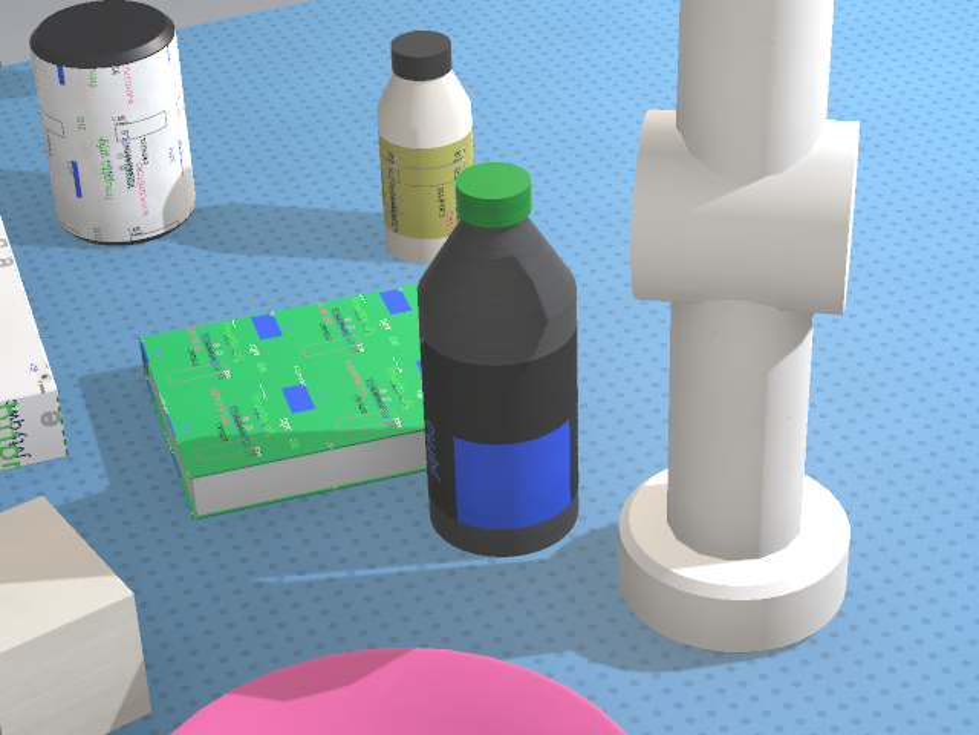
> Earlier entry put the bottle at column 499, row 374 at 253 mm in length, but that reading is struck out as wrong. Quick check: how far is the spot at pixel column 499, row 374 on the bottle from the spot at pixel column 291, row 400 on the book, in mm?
Just about 148 mm.
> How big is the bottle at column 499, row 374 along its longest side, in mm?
My estimate is 171 mm.
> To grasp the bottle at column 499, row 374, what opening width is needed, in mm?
Somewhere near 64 mm.
